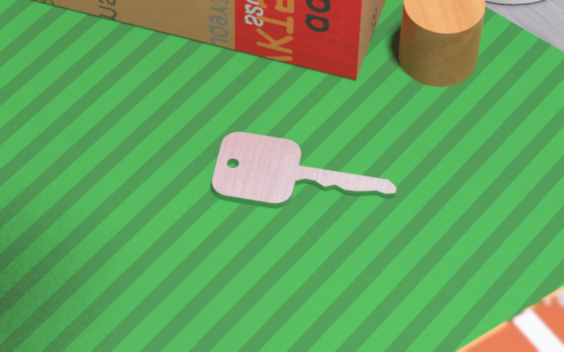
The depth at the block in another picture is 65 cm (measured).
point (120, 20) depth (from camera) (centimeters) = 70
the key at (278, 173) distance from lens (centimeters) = 66
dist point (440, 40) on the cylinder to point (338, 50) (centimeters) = 4
